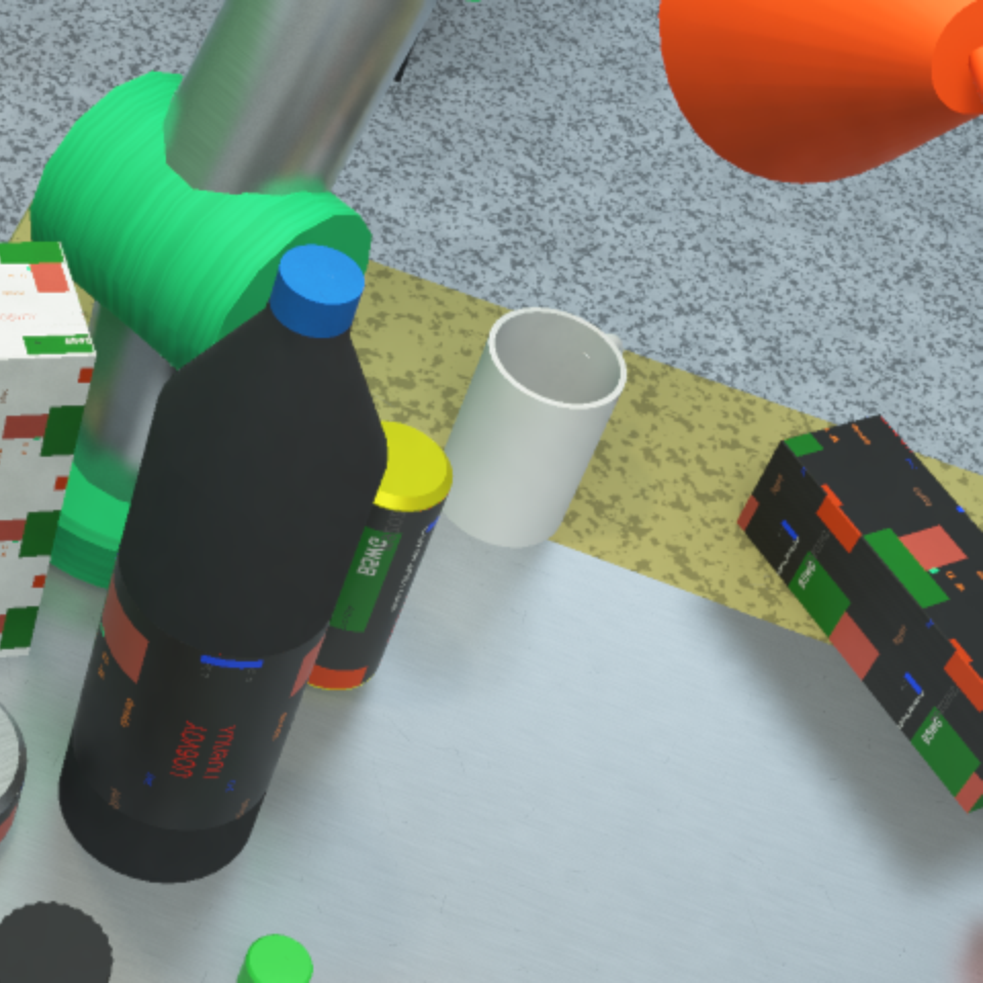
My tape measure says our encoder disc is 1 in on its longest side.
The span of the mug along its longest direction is 5 in.
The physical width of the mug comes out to 3 in.
